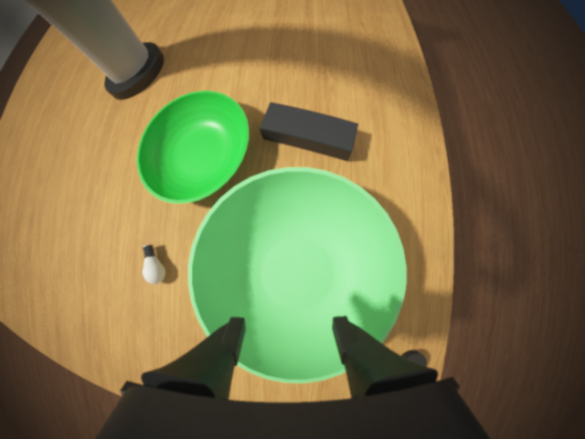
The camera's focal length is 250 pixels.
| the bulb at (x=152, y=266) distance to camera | 19.7 centimetres |
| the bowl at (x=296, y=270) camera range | 20.7 centimetres |
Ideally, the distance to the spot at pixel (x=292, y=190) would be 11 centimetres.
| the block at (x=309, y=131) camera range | 20.4 centimetres |
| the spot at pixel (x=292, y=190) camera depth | 19.2 centimetres |
